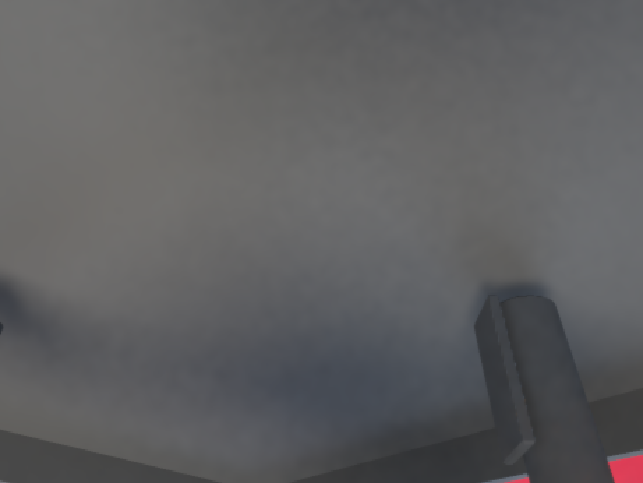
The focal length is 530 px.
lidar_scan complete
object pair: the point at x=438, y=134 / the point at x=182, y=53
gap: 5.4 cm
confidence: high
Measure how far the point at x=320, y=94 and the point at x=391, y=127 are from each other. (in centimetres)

Straight line: 1.7 cm.

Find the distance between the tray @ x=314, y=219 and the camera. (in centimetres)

13.5 cm from the camera.

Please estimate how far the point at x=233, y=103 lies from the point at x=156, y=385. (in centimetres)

15.2 cm

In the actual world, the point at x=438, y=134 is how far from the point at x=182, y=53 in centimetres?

Straight line: 5.4 cm.

